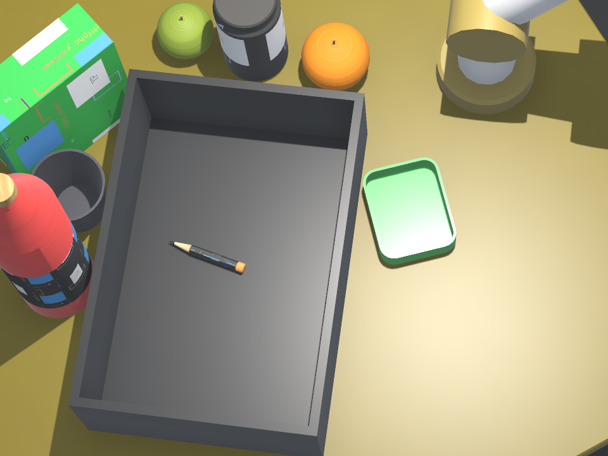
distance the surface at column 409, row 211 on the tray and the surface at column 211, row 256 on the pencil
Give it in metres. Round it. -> 0.2 m
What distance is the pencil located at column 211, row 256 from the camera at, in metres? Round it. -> 2 m
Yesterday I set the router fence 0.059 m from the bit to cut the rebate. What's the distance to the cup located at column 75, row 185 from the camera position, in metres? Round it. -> 2.1 m
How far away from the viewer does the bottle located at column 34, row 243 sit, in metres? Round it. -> 1.8 m
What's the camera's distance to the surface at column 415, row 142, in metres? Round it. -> 2.1 m
